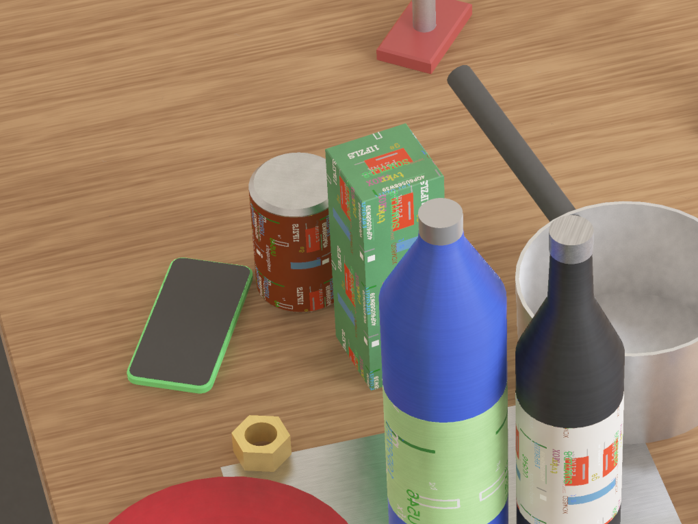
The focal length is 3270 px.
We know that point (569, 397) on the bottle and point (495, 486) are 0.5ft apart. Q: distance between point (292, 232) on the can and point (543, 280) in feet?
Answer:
0.8ft
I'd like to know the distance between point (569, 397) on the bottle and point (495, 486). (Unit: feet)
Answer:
0.5ft
